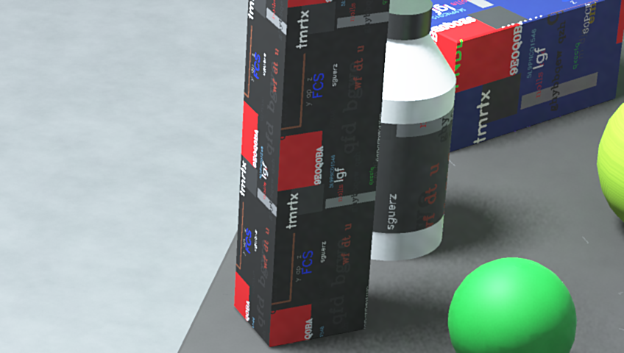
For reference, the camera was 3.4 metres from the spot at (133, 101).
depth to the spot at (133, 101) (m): 3.4
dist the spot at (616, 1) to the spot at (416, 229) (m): 0.258
